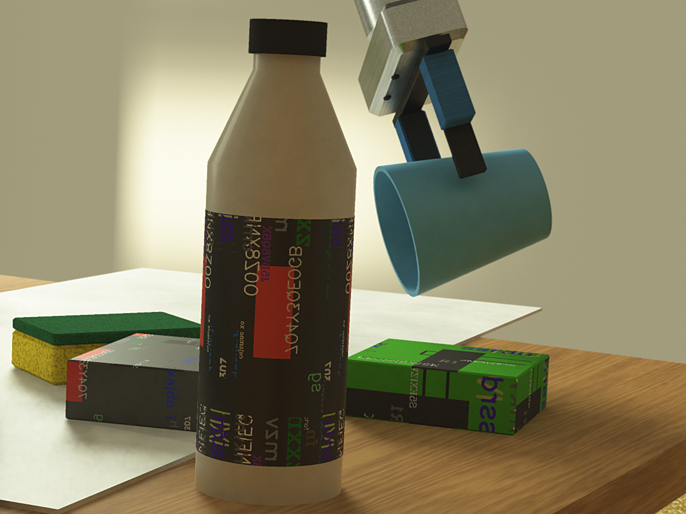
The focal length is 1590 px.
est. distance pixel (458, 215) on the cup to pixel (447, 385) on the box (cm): 17.6
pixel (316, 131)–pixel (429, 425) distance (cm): 21.1
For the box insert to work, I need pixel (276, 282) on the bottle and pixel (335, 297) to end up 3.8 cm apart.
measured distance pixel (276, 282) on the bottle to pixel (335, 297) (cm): 2.5
